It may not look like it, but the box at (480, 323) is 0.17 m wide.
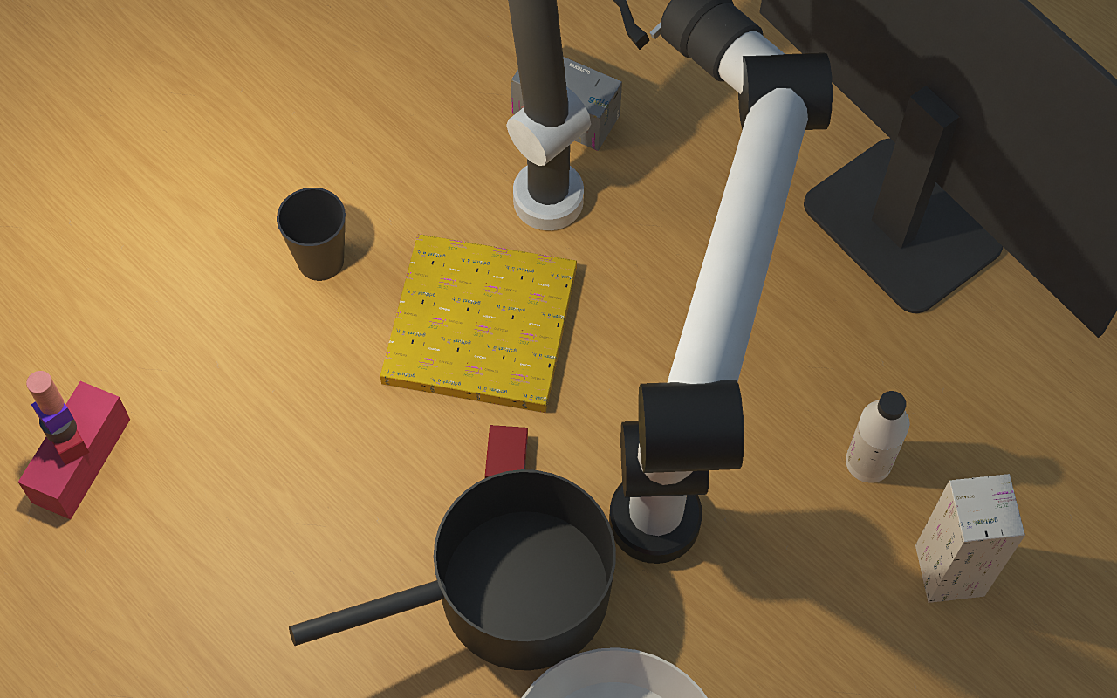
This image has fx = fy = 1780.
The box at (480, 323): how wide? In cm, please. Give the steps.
Real span: about 17.0 cm (given)
No estimate is needed, so the answer is 17.0 cm.
